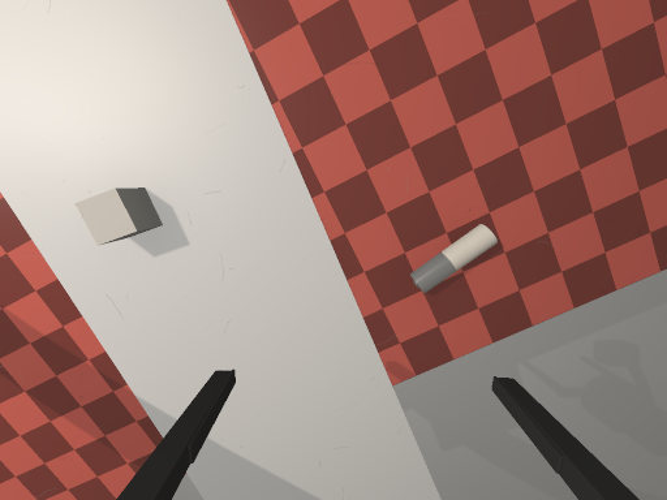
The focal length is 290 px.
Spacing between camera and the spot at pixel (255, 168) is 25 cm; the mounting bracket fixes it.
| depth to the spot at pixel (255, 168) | 25 cm |
